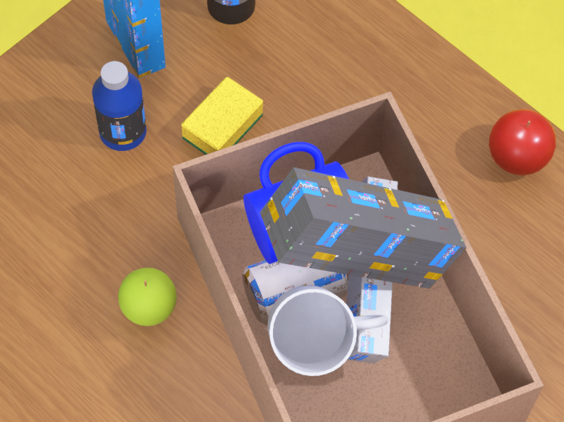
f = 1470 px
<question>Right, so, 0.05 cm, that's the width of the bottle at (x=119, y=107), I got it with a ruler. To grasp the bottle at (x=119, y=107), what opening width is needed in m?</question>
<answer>About 0.05 m, going by the photo. Is 0.05 cm a typo?</answer>
